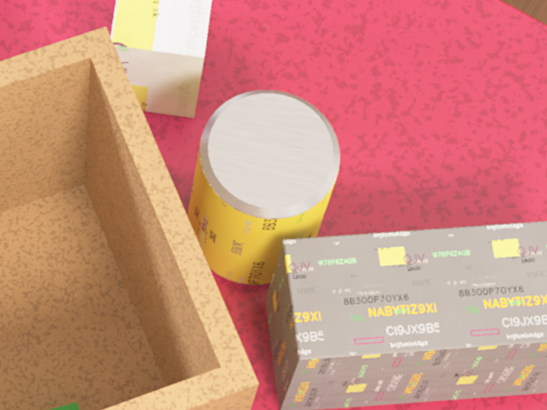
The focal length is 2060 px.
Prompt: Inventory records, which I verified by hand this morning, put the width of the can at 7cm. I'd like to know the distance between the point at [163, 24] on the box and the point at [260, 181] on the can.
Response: 12cm

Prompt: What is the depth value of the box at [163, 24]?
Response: 113cm

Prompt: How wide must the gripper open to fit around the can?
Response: 7cm

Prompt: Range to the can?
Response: 106cm

